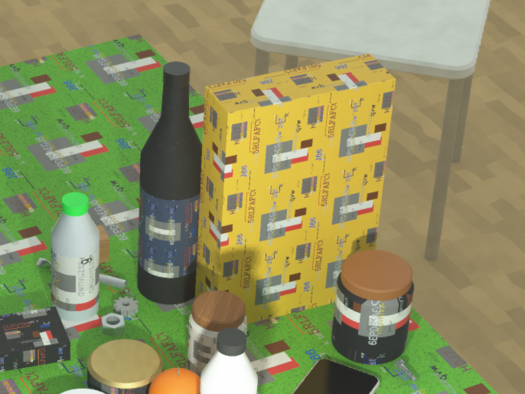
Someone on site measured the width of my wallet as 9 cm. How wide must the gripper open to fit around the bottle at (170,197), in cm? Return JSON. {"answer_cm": 7}
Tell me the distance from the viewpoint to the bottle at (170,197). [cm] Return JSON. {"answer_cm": 211}
